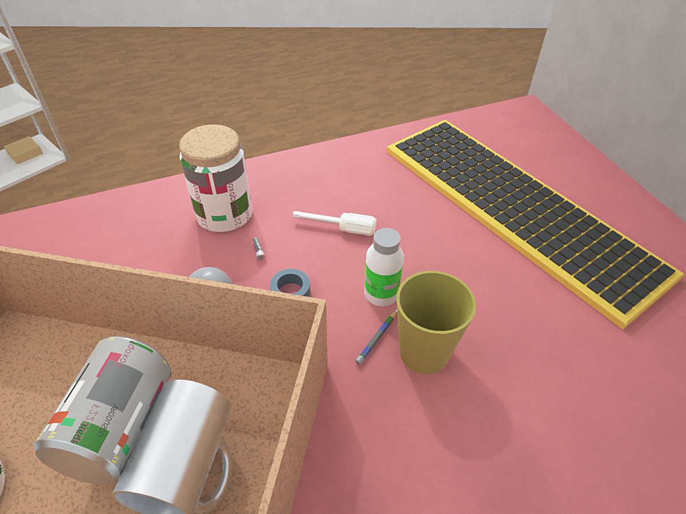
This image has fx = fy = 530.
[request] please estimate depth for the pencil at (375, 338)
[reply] 0.614 meters
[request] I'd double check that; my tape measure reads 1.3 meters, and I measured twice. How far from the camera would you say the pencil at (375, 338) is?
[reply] 1.3 meters
